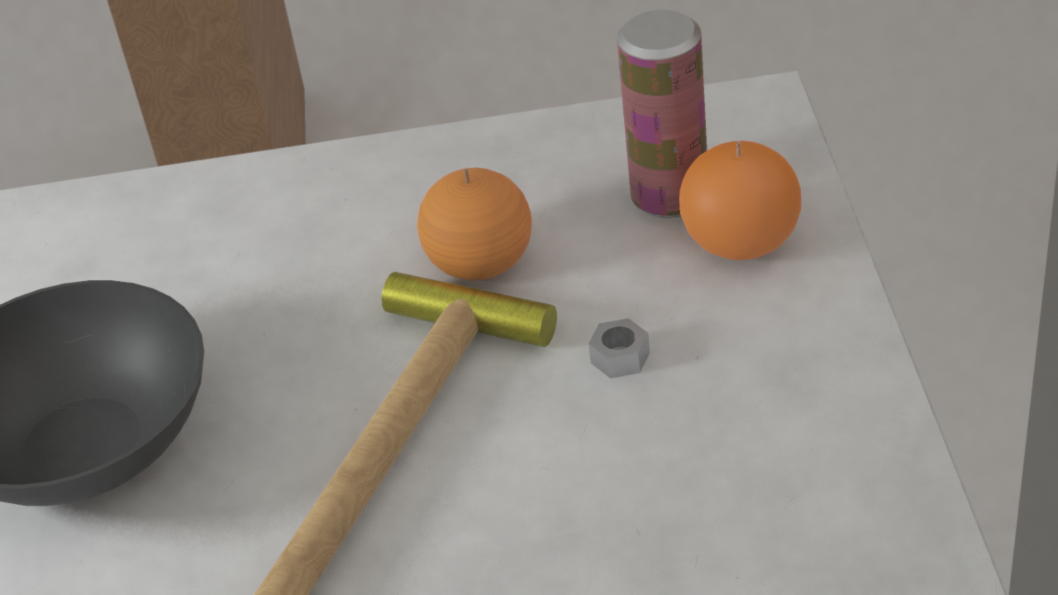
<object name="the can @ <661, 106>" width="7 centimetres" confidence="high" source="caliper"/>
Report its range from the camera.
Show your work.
Real span: about 7.0 cm, as given
Opposite edges: (623, 116), (704, 111)
Span in pixels = sqrt((704 - 623)^2 + (116 - 111)^2) = 81 px
Focal length: about 1780 px
Depth = focal length * real span / span in pixels = 1780 * 7.0 / 81 = 153.8 cm
